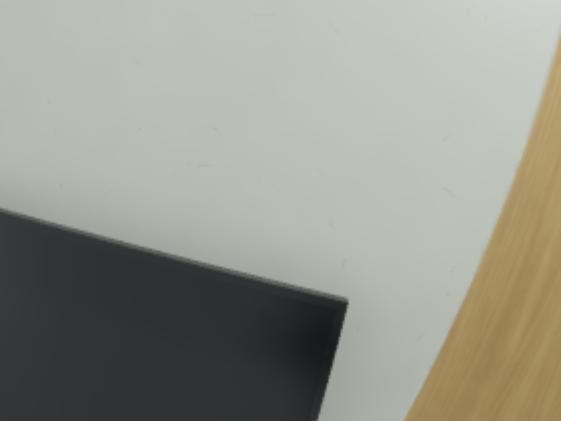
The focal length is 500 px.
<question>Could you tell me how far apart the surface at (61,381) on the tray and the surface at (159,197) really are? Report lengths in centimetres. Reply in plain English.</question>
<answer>Just about 10.2cm.</answer>
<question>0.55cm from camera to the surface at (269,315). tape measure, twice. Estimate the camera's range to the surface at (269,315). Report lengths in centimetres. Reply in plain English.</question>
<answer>It looks closer to 20.3cm, so I'd double-check that 0.55cm.</answer>
